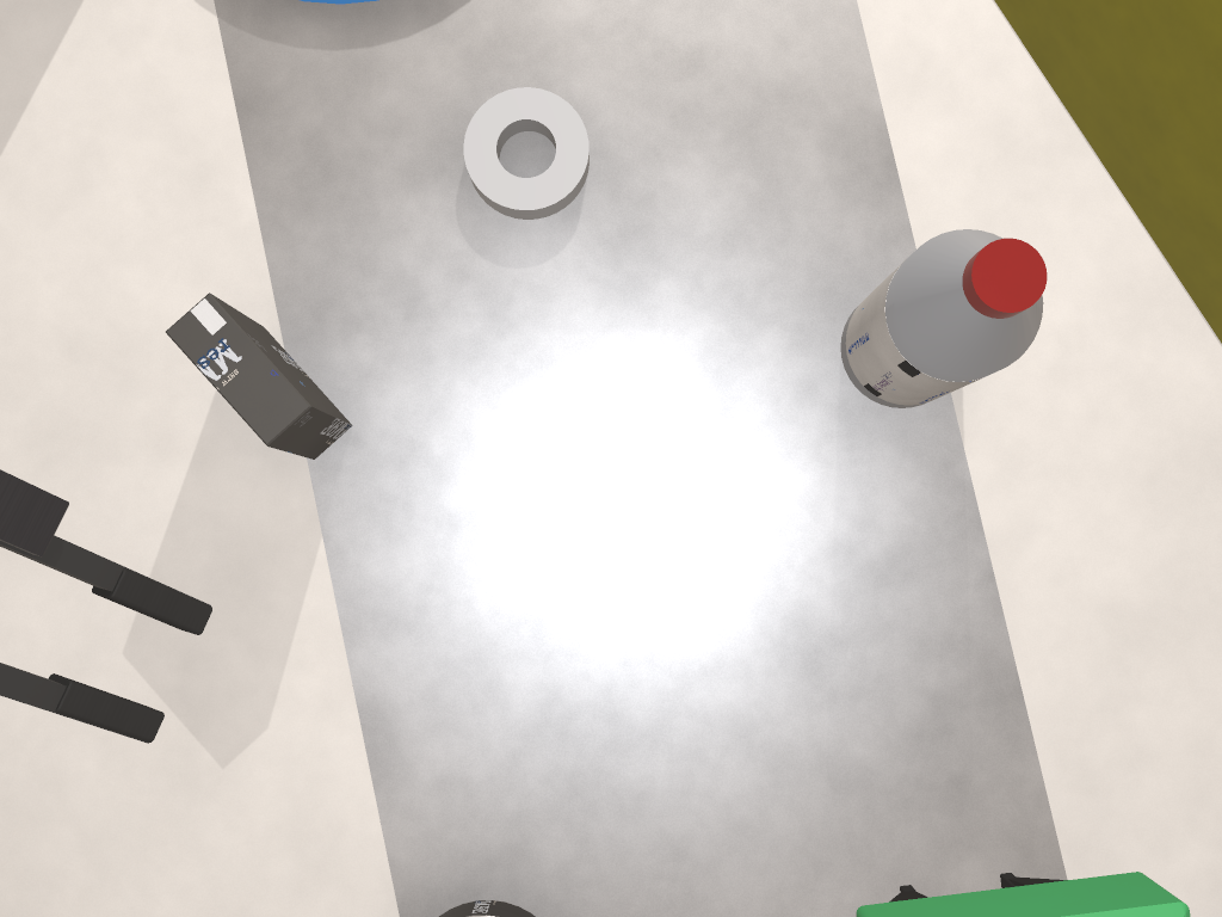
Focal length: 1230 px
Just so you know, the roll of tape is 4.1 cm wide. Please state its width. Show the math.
True size = 4.1 cm (your figure)
So the width is 4.1 cm.
